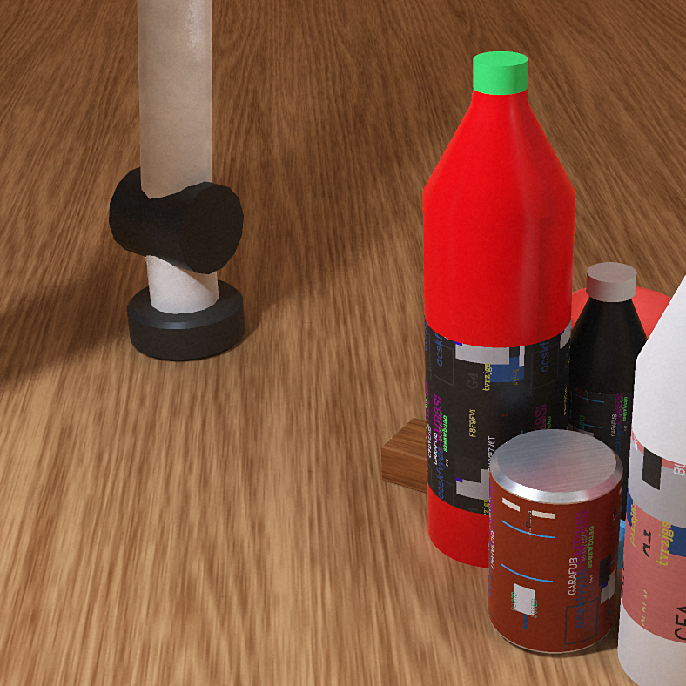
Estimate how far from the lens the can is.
0.755 m
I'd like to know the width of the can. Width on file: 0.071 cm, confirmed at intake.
I think there's been a mix-up: it looks like 0.071 m, not 0.071 cm.
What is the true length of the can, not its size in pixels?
0.126 m
